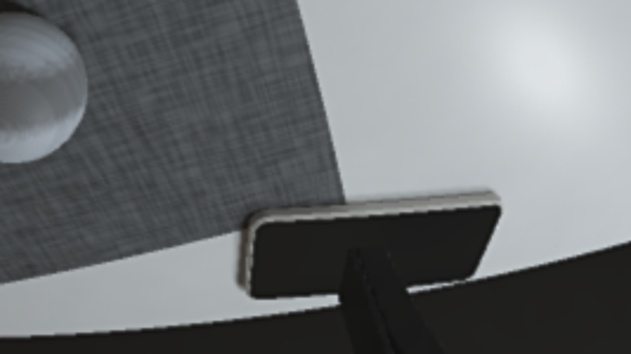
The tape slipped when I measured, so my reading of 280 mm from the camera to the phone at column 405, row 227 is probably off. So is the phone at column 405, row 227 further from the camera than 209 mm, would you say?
yes
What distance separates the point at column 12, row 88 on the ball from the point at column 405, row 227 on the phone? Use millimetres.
216 mm
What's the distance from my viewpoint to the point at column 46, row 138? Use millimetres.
198 mm
